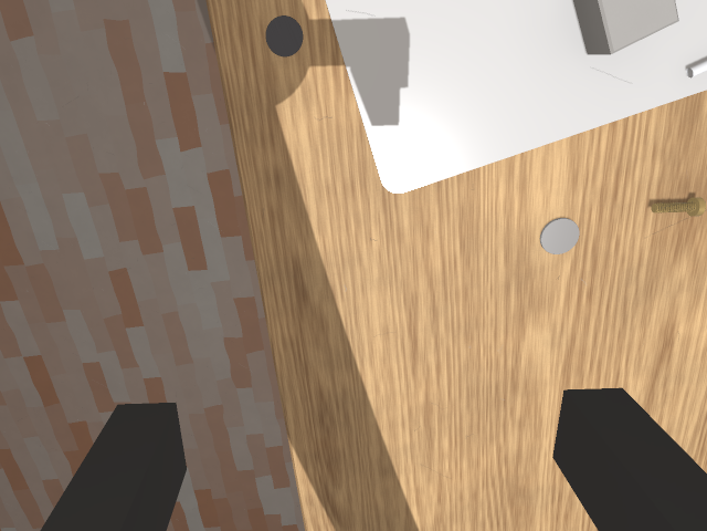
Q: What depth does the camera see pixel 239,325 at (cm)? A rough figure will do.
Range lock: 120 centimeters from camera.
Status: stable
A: 120 centimeters
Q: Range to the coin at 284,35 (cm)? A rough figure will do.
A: 26 centimeters
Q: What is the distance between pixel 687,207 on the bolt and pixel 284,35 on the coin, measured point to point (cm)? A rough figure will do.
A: 25 centimeters
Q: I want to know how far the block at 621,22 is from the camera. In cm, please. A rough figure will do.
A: 25 centimeters
